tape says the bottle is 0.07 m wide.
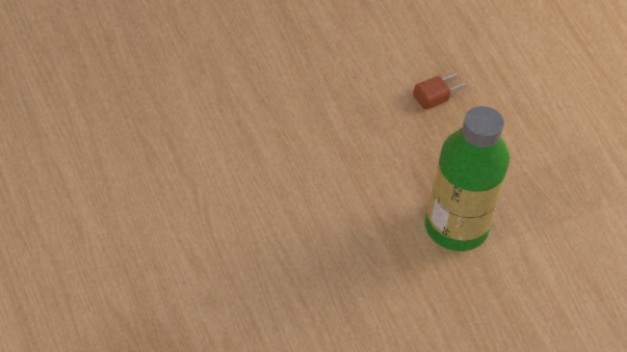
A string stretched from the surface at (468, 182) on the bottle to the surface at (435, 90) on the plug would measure 0.24 m.
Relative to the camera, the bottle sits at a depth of 1.73 m.
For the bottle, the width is 0.07 m.
